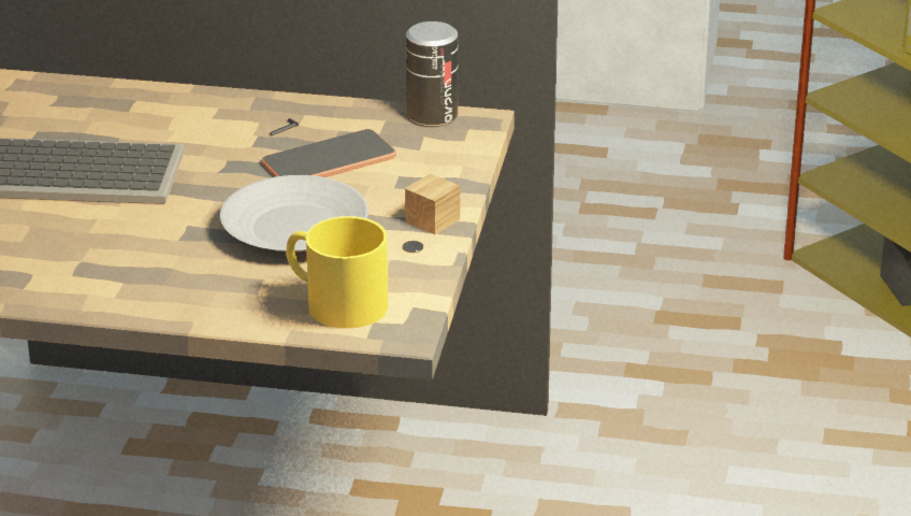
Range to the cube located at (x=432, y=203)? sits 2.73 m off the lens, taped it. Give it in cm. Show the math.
Distance from the camera = 273.0 cm (as stated)
Answer: 273.0 cm
